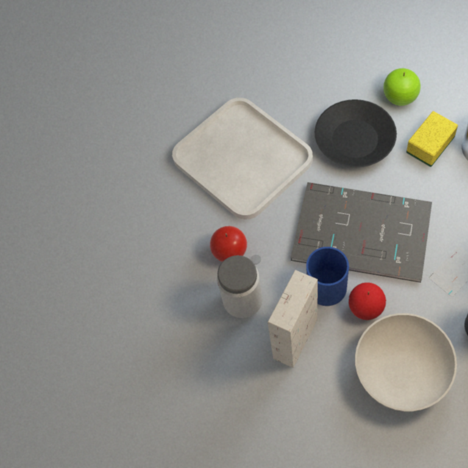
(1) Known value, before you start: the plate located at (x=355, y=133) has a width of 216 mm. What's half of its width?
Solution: 108 mm
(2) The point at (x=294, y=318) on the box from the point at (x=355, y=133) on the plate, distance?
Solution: 680 mm
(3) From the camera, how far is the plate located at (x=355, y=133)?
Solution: 2037 mm
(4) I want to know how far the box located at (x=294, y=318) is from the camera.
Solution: 1545 mm
